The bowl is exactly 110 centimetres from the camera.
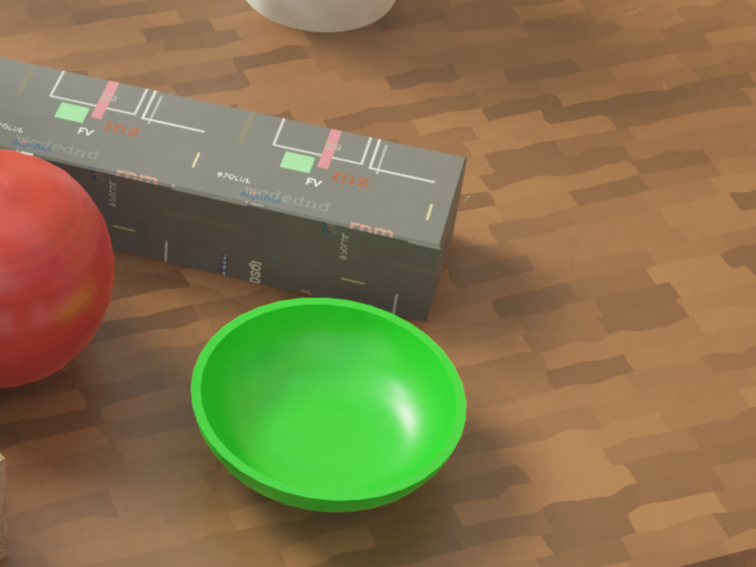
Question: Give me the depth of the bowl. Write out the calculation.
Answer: Depth = 110.0 cm (your figure)
There's nothing to calculate: the depth is 110.0 cm.
